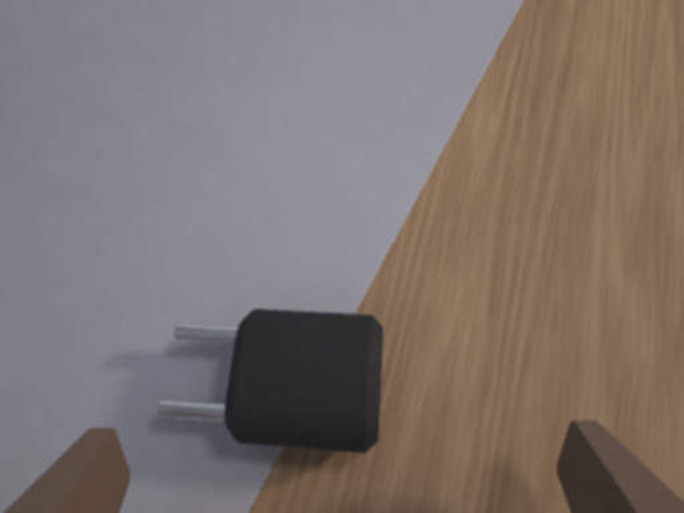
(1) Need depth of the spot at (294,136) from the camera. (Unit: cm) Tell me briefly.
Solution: Roughly 15.7 centimetres.
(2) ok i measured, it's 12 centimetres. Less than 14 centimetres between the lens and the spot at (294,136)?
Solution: Yes.
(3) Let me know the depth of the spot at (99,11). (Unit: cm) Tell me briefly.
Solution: 14.2 centimetres.
